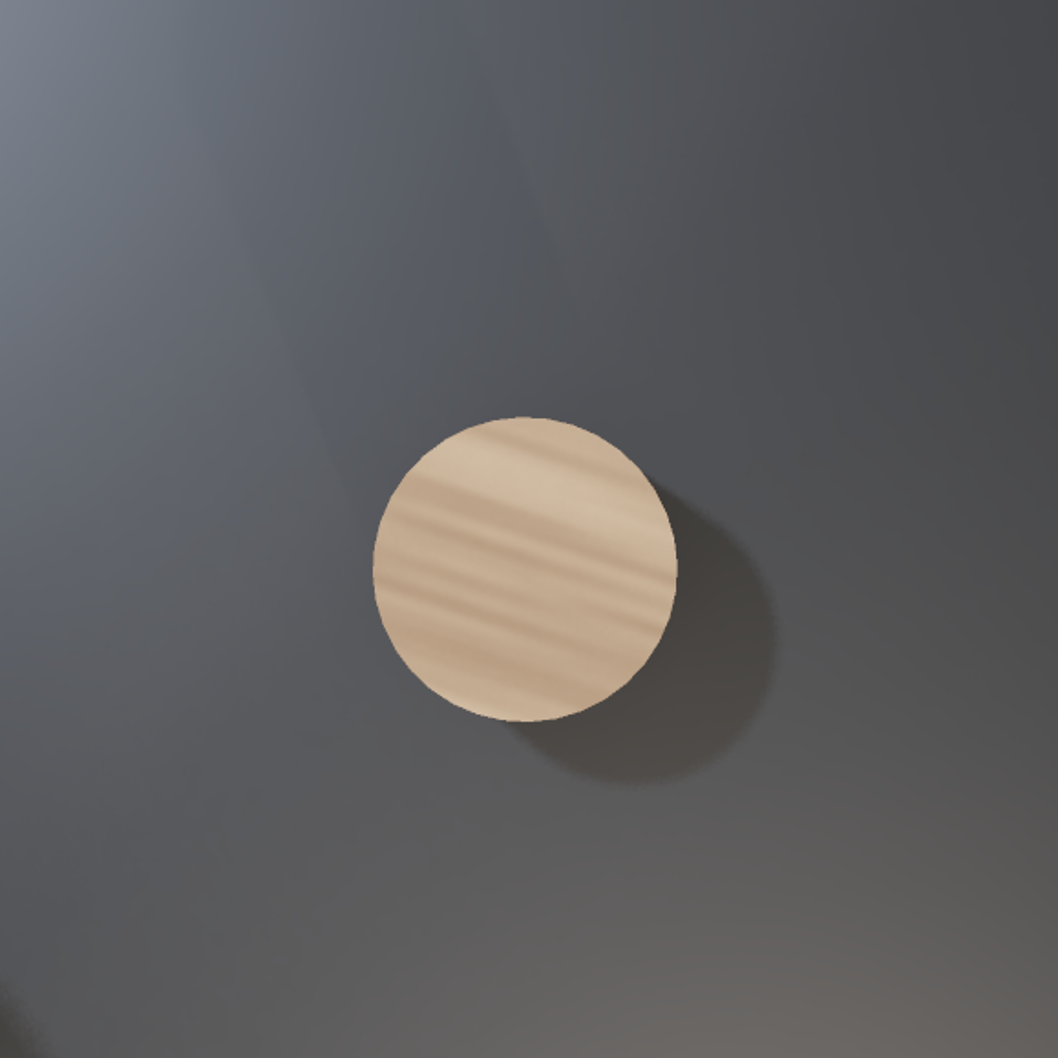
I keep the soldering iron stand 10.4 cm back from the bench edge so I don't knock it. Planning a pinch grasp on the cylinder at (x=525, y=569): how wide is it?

3.9 cm

